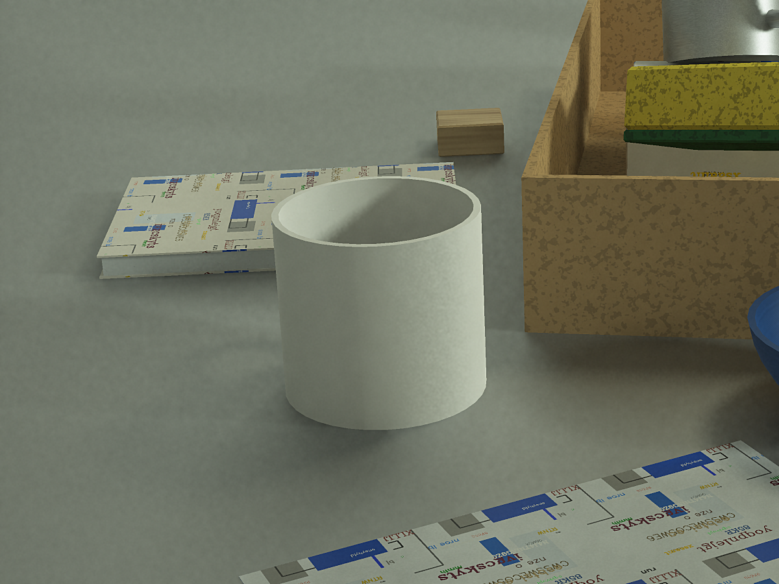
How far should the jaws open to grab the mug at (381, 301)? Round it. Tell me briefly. My estimate is 8 cm.
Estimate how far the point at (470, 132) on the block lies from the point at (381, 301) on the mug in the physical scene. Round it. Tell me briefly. Looks like 37 cm.
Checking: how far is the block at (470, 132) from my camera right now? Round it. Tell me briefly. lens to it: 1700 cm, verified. 1700 cm can't be right. It looks like about 102 cm.
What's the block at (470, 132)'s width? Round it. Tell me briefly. I'd say 4 cm.
